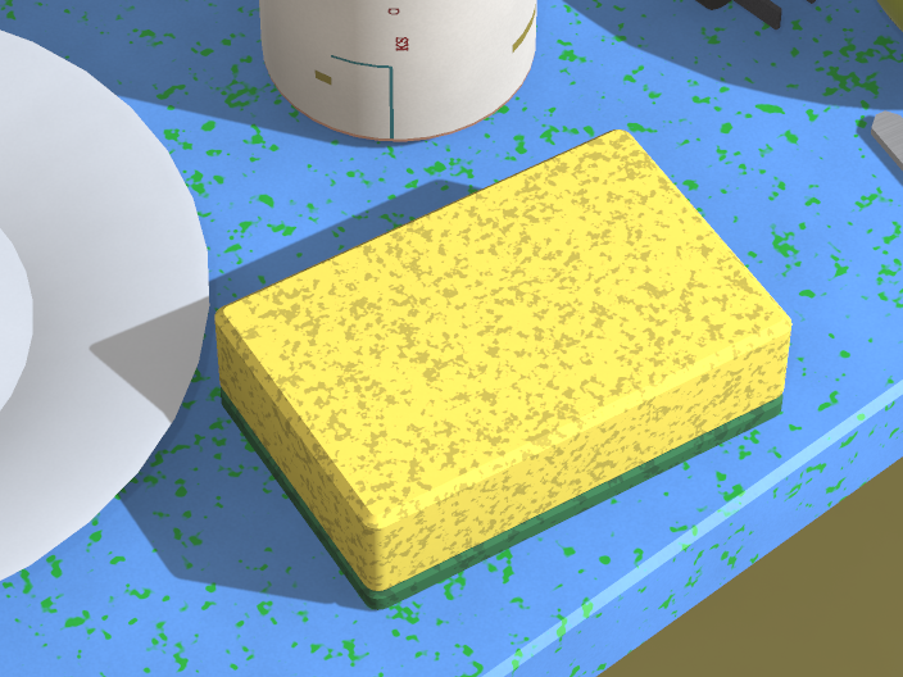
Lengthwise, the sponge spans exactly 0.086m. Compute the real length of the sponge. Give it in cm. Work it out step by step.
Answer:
True size: about 8.6 cm (your figure)
There's nothing to calculate: the length is 8.6 cm.
